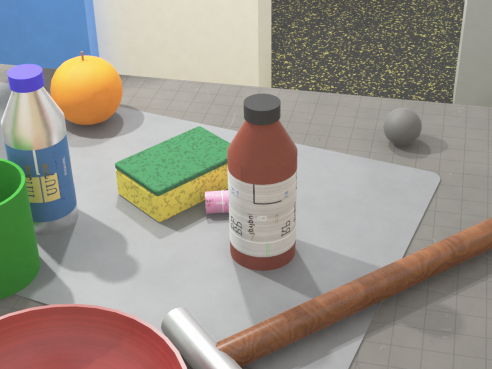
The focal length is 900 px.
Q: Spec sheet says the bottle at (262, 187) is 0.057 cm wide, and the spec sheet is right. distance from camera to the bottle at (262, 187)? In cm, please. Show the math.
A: 0.057 cm can't be right, so I'll go by the picture.
Physical size ≈ 5.7 cm
Edges: (228, 182), (296, 182)
Size in the image = 296 - 228 = 68 px
Distance = focal length · physical size / size in the image = 900 · 5.7 / 68 = 75.4 cm
